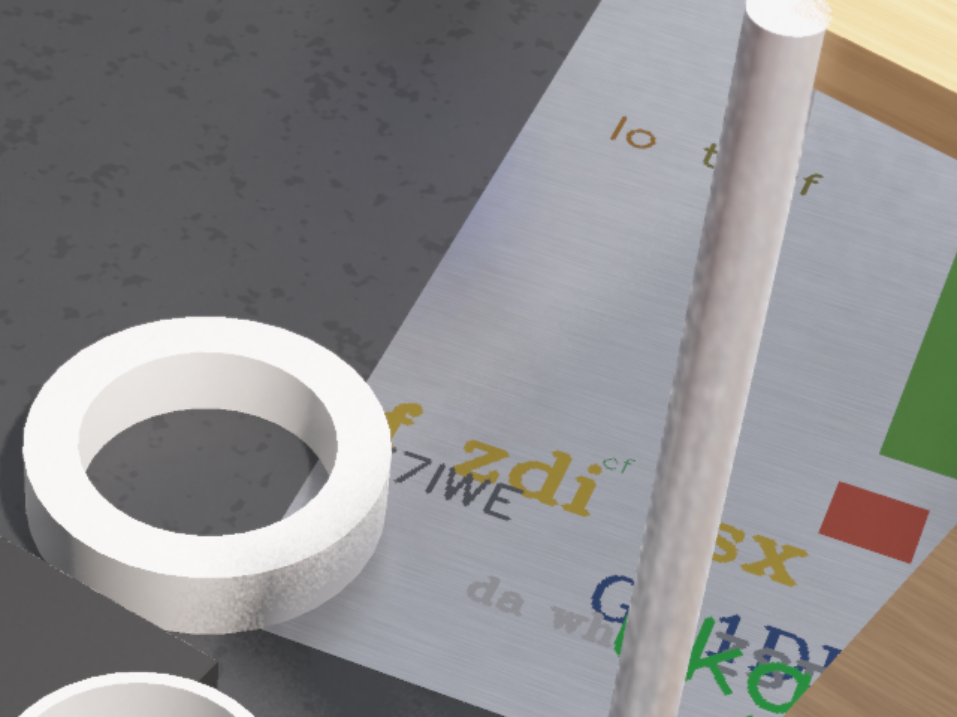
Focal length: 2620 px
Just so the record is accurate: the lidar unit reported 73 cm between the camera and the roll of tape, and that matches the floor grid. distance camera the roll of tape 73 cm
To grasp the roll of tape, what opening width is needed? approximately 10.4 cm
